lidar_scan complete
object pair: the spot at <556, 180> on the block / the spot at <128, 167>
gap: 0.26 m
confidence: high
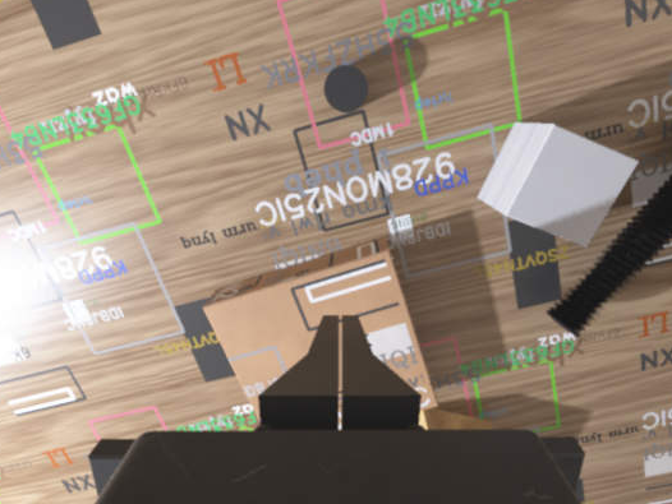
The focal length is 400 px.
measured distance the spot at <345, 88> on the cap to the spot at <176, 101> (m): 0.107
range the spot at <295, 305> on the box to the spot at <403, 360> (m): 0.083
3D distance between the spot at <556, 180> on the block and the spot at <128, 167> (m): 0.26
